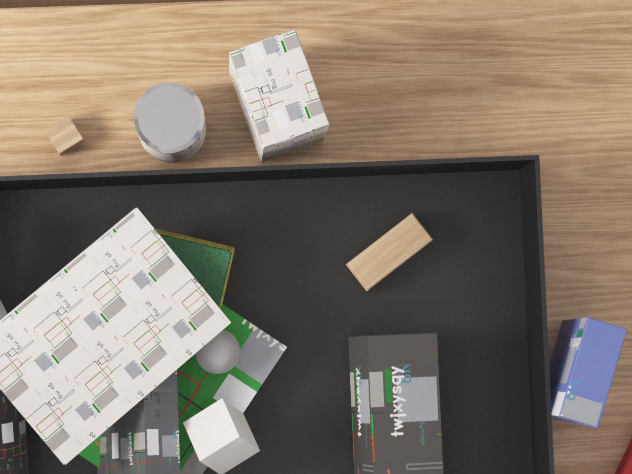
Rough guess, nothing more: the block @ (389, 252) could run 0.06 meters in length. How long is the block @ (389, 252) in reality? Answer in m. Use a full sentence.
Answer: The overall length of the block @ (389, 252) works out to 0.08 meters.
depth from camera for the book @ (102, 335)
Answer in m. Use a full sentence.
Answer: Measured from the camera, the book @ (102, 335) is 2.15 meters away.
